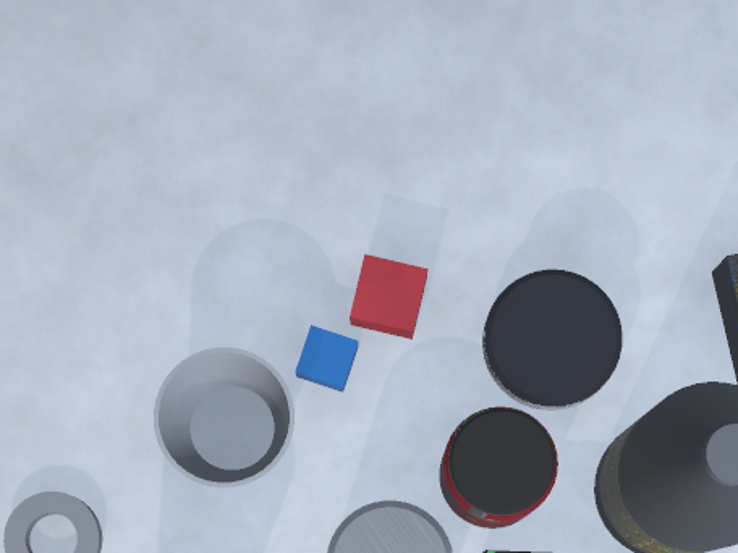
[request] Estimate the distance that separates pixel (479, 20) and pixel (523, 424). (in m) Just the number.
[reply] 0.3
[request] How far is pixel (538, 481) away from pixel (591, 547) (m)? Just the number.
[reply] 0.15
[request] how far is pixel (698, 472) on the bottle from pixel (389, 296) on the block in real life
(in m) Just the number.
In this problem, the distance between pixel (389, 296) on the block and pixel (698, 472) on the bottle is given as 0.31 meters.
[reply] 0.31
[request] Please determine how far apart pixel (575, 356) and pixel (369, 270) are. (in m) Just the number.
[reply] 0.13
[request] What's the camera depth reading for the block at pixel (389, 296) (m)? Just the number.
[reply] 1.48
